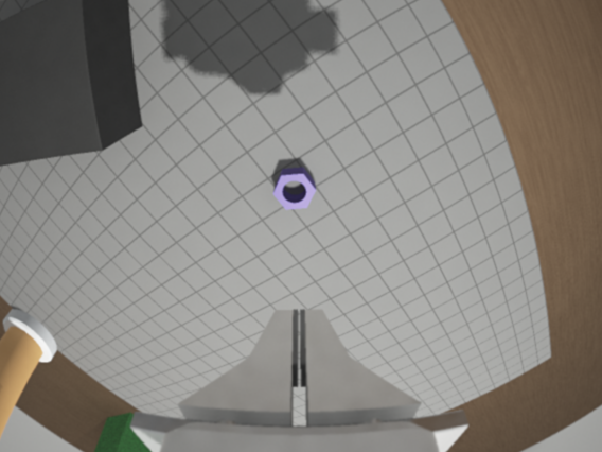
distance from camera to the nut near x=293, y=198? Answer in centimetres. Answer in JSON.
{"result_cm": 23.7}

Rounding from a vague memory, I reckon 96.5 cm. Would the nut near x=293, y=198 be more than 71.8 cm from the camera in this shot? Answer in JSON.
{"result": false}

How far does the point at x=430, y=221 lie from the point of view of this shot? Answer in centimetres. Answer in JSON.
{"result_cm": 25.3}

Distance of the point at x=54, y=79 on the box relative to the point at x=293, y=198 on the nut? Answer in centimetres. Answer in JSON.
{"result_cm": 17.9}

